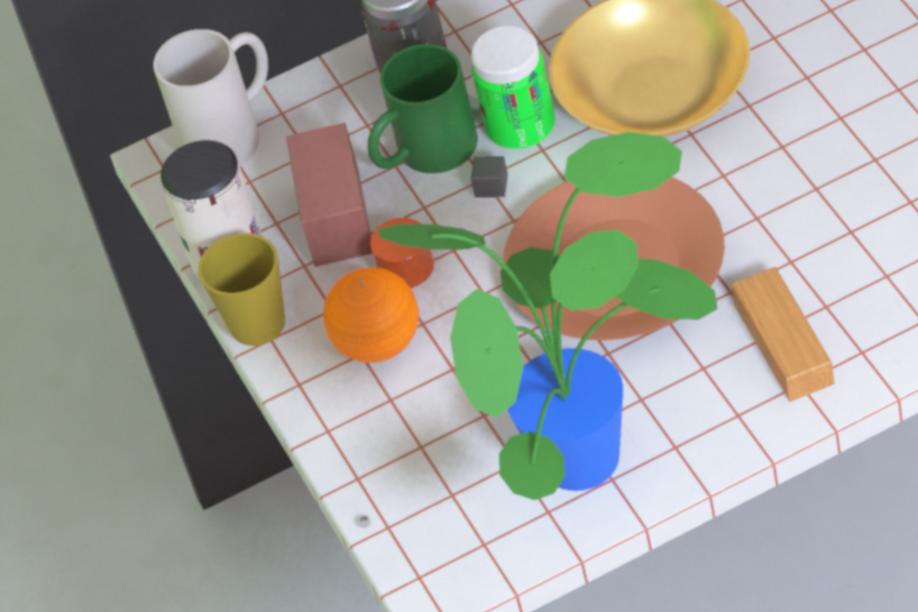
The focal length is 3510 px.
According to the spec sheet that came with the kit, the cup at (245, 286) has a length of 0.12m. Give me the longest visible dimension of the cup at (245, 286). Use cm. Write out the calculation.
Actual span ≈ 12.0 cm (your figure)
There's nothing to calculate: the length is 12.0 cm.
